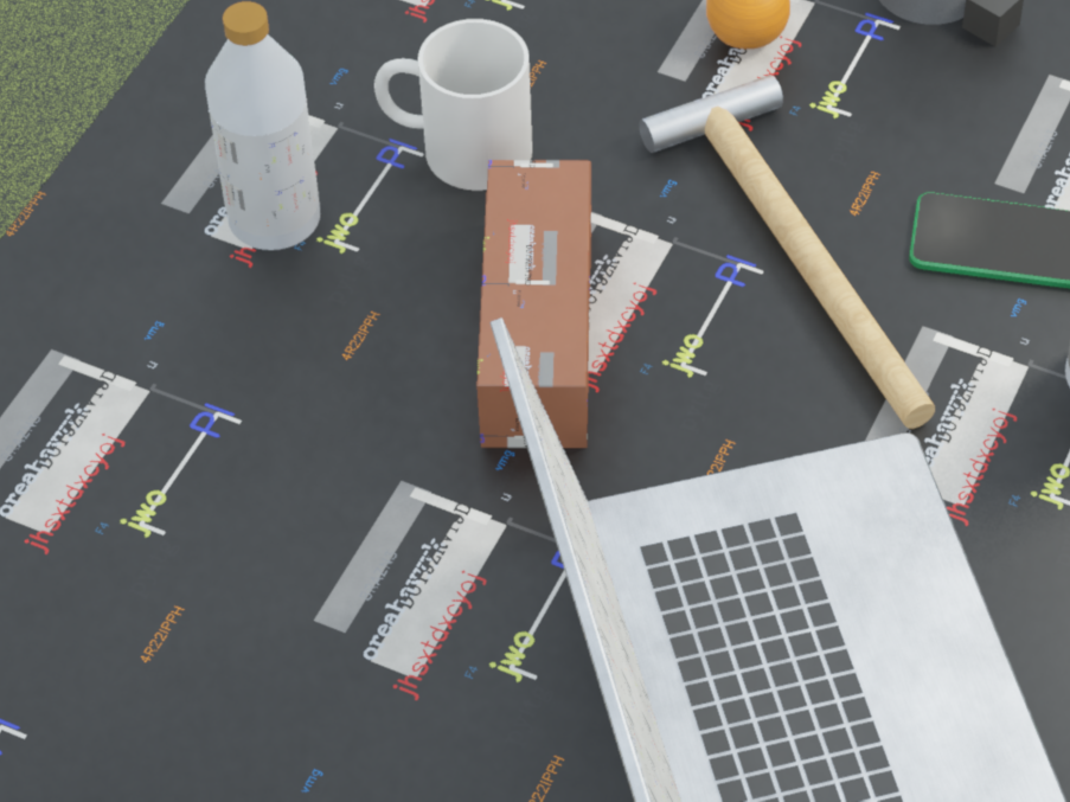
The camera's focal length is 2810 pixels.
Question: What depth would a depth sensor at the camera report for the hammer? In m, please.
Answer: 2.07

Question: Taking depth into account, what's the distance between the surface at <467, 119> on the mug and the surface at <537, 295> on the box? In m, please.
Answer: 0.17

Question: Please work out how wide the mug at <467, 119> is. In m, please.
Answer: 0.09

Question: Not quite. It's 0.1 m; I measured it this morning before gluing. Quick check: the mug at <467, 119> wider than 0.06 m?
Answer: Yes.

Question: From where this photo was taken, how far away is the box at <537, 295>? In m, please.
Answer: 2.1

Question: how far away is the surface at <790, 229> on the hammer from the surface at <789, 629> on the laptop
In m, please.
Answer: 0.37

